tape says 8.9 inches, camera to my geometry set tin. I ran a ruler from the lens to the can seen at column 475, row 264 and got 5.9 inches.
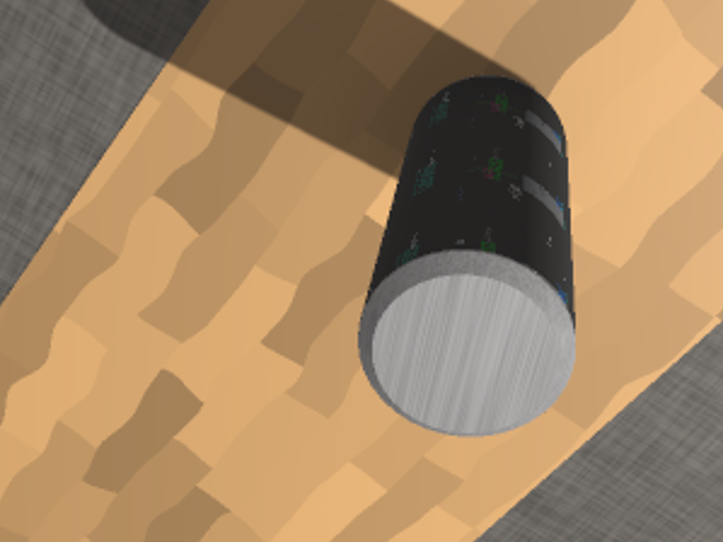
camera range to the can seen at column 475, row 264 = 5.9 inches
